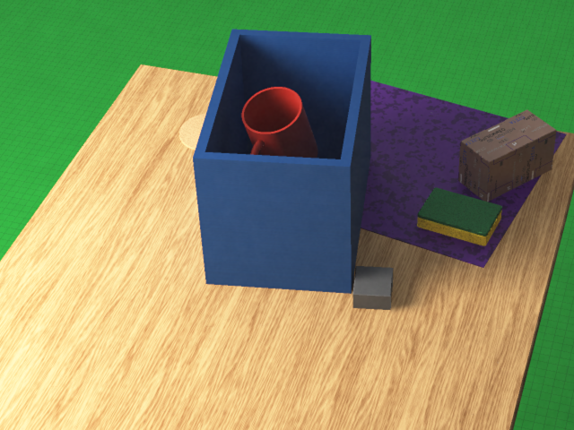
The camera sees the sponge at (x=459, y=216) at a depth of 1.87m.
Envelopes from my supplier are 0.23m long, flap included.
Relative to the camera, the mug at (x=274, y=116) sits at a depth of 1.84m.
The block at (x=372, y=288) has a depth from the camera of 1.77m.
